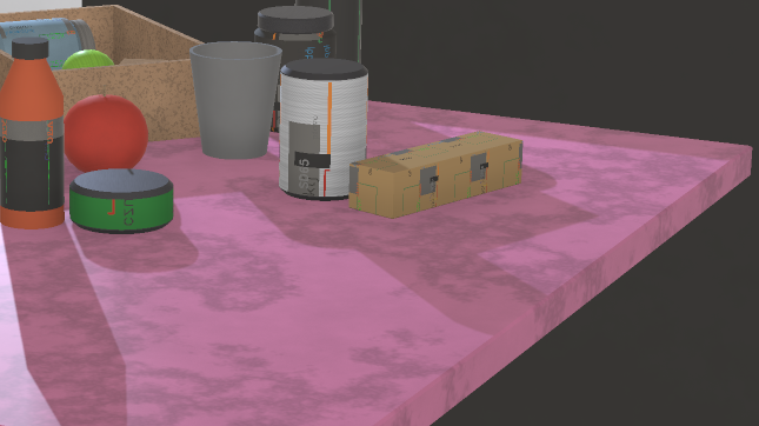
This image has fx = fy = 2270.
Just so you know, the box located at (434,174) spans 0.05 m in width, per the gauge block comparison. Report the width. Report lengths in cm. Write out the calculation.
Actual size ≈ 5.0 cm (as stated)
No estimate is needed, so the answer is 5.0 cm.
